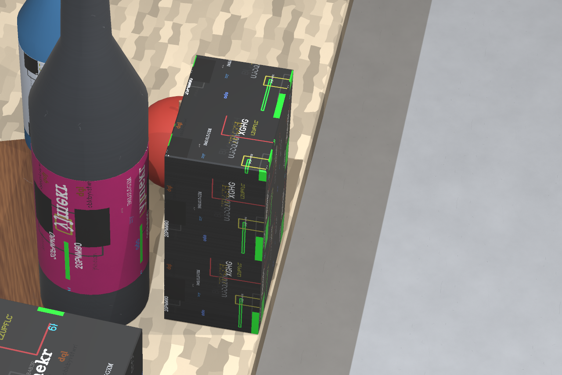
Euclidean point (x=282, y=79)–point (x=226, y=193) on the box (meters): 0.09
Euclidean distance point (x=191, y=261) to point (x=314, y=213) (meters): 1.33
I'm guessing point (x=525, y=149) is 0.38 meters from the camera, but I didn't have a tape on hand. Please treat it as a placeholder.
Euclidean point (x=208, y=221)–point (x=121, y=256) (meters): 0.07
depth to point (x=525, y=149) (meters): 2.81
